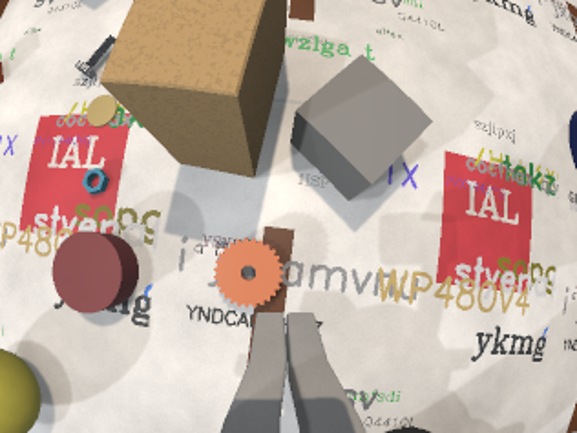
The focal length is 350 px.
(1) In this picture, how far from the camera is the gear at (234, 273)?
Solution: about 16.1 centimeters
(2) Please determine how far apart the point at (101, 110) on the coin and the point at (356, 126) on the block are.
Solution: about 14.4 centimeters
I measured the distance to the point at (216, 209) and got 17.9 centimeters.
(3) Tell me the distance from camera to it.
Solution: 17.9 centimeters
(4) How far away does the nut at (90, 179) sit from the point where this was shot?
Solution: about 17.5 centimeters
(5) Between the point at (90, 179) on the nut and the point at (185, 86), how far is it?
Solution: about 12.2 centimeters
